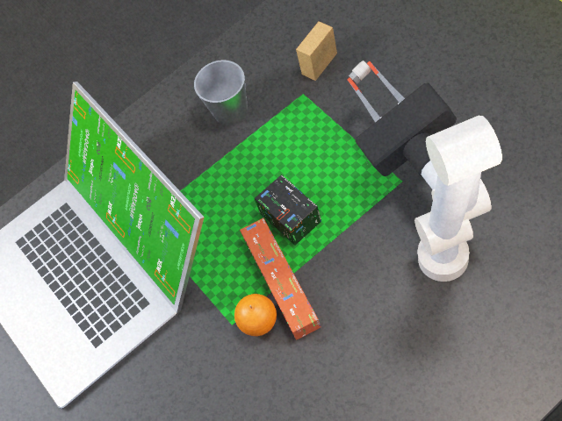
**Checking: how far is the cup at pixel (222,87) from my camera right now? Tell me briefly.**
149 cm or so.

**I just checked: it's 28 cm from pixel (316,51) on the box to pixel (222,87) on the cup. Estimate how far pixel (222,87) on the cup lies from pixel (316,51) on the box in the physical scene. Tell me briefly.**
28 cm

